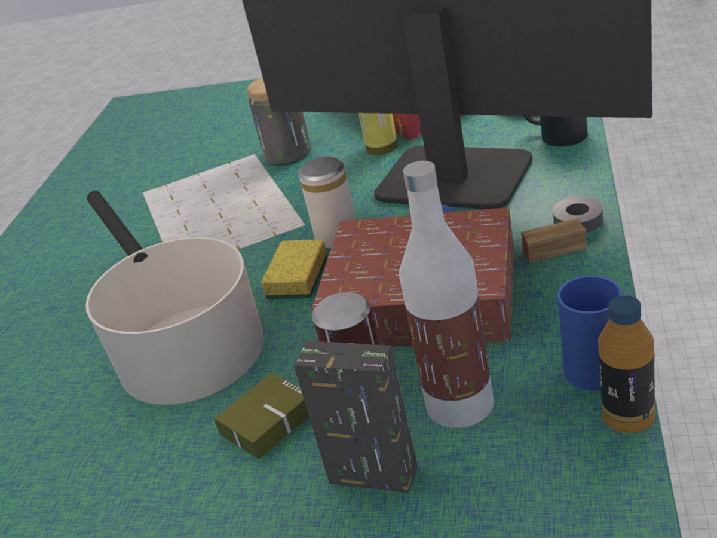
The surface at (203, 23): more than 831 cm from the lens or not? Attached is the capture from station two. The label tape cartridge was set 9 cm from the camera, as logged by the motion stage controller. no
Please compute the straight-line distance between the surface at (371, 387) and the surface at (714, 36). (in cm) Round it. 352 cm
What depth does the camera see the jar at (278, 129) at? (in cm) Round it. 154 cm
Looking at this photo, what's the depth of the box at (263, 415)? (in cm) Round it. 102 cm
